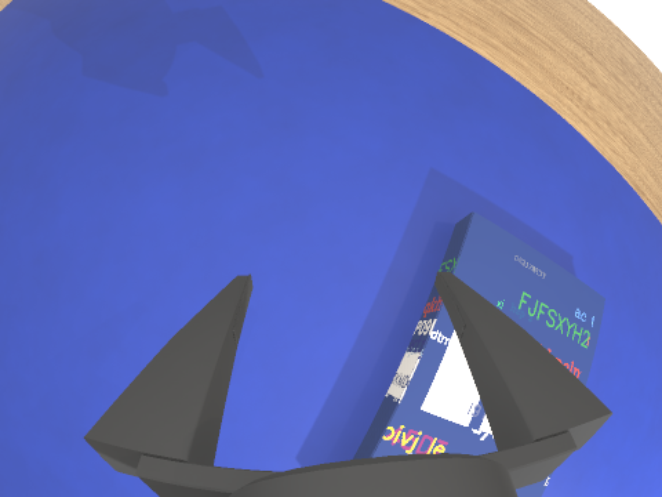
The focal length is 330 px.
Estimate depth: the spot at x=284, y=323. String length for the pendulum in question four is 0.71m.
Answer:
around 0.236m
